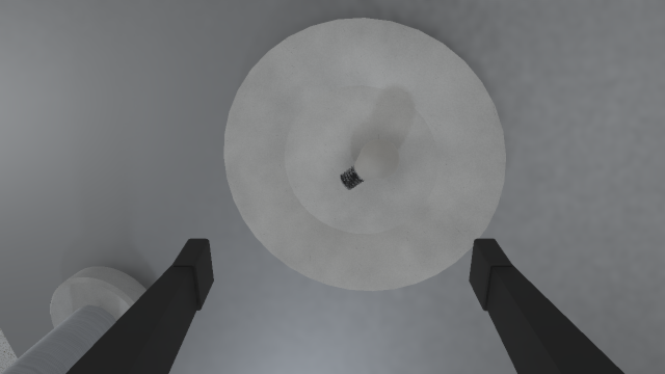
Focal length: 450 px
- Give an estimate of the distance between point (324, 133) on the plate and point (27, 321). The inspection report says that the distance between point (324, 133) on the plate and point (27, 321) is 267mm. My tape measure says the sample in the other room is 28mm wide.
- 267mm
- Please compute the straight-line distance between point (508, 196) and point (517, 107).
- approximately 45mm
